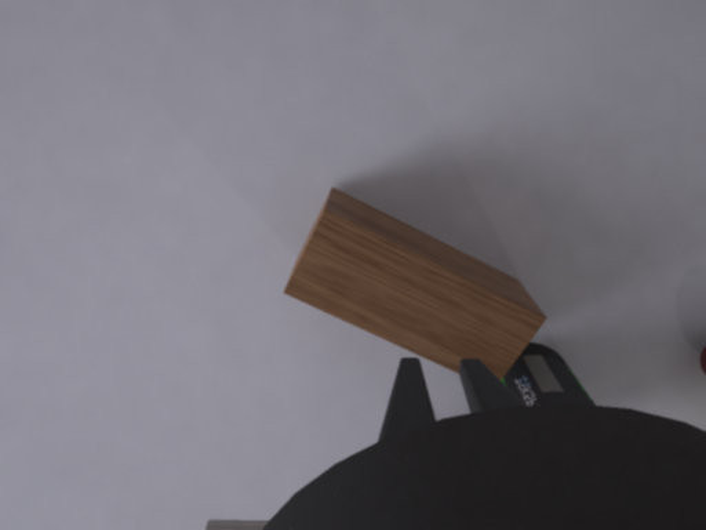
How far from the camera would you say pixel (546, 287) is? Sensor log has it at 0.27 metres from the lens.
0.27 metres.
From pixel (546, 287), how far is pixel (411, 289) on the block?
I get 0.097 metres.
